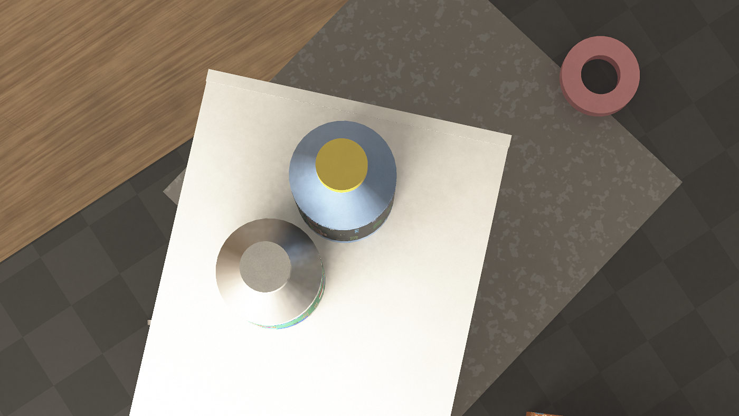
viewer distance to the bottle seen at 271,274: 1.145 metres
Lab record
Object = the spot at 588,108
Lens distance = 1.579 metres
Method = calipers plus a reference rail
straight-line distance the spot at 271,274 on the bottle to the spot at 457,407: 0.465 metres
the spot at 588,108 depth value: 1.579 metres
